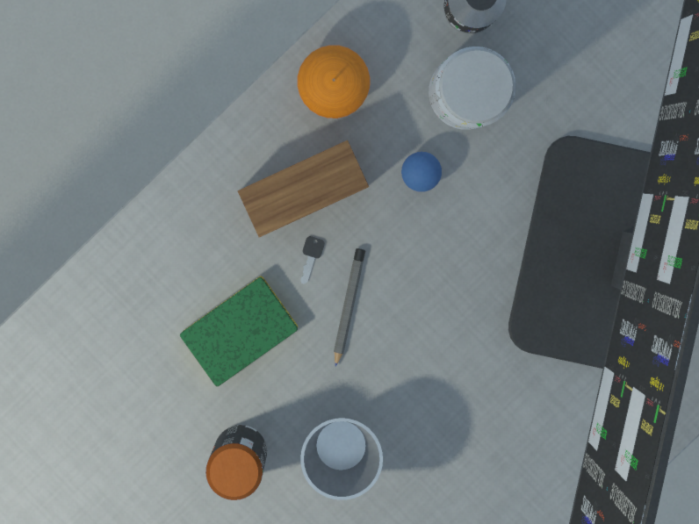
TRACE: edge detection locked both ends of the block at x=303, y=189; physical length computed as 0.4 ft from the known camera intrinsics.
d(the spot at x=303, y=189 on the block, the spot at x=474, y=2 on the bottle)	0.9 ft
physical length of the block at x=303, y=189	0.4 ft
